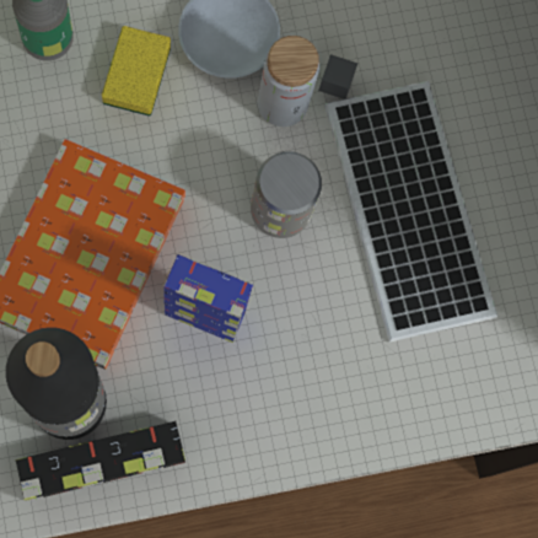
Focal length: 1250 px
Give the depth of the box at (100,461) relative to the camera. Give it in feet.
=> 4.6 ft
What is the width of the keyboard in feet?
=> 0.4 ft
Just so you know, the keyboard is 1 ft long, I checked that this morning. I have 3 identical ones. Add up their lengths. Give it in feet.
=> 3 ft
